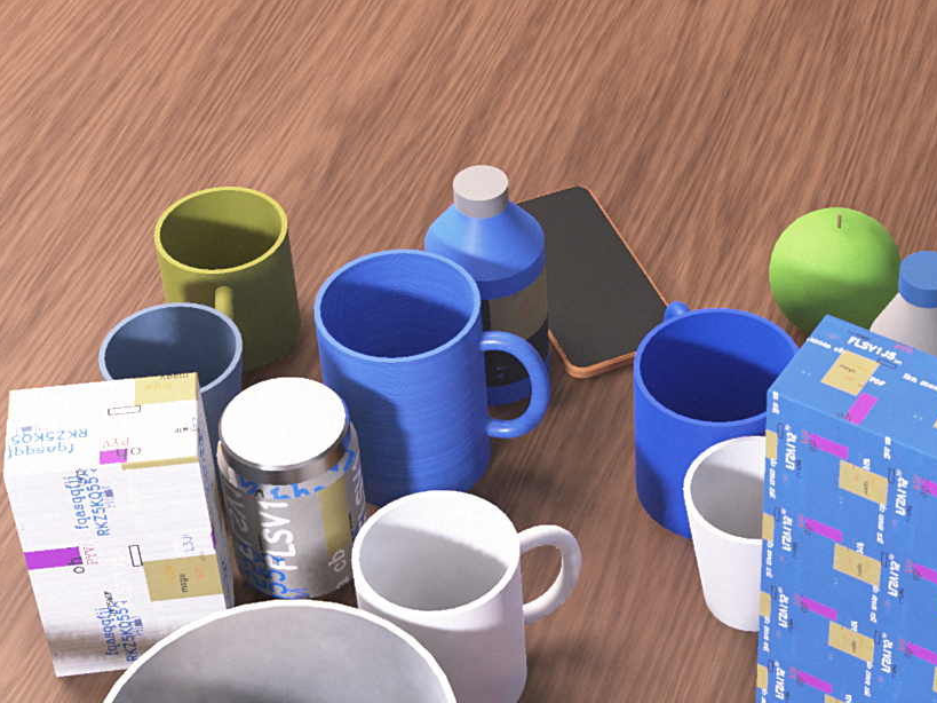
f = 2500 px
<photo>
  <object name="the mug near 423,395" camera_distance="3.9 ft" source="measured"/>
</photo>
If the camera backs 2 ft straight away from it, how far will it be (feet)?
That would be 5.9 ft.
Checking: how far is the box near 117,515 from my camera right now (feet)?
The camera is 3.6 ft from the box near 117,515.
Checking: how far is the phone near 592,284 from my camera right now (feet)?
It's 4.4 ft away.
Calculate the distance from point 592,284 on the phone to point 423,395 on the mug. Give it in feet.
0.6 ft
